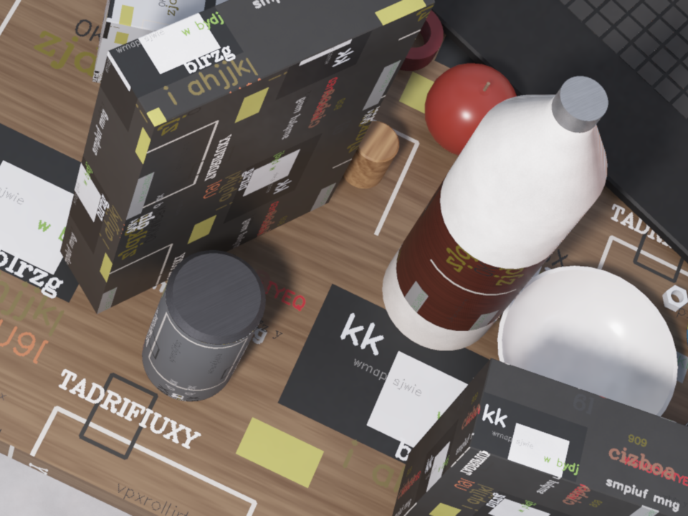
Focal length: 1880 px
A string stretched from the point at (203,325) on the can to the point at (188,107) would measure 19 centimeters.
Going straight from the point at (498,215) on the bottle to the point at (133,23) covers 31 centimeters.
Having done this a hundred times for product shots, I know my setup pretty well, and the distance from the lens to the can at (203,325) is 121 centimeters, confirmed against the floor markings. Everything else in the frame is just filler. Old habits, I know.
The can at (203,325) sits 121 centimeters from the camera.
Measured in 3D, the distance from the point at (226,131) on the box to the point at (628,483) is 33 centimeters.
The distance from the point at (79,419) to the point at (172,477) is 8 centimeters.
